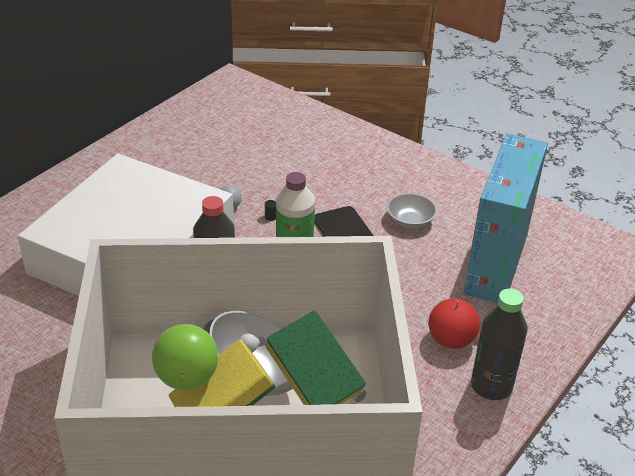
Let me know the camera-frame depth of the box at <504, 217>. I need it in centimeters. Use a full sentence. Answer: The camera is separated from the box at <504, 217> by 131.6 centimetres.
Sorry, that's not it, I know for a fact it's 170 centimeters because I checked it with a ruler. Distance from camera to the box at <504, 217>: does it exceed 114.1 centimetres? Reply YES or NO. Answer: YES.
